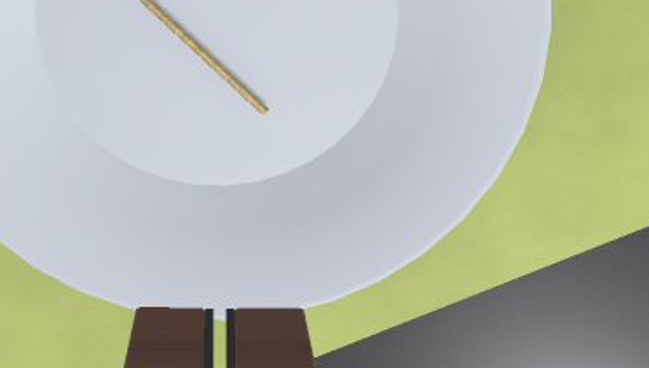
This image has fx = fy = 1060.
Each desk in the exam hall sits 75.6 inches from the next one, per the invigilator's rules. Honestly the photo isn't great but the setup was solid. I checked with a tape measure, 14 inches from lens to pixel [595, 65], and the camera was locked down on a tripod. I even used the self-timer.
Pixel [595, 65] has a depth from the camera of 14 inches.
